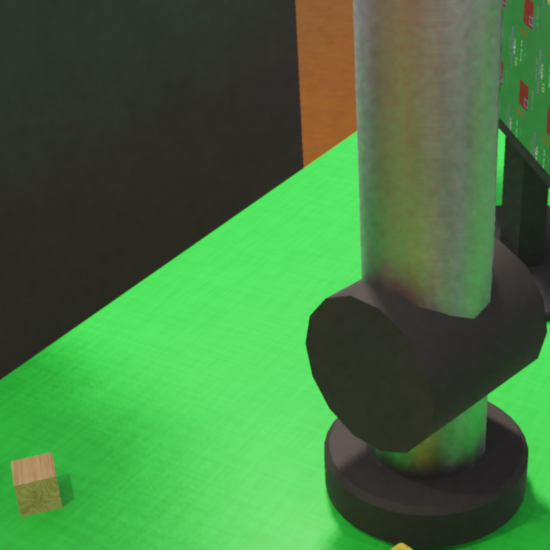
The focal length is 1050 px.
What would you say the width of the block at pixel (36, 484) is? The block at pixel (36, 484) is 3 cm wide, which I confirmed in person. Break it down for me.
Real size = 3.0 cm (from the question)
There's nothing to calculate: the width is 3.0 cm.
